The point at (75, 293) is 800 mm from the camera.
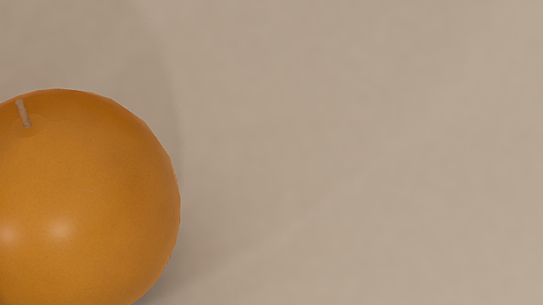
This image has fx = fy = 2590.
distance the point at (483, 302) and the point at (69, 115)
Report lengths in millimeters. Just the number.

142

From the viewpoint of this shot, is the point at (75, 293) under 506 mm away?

Nope.

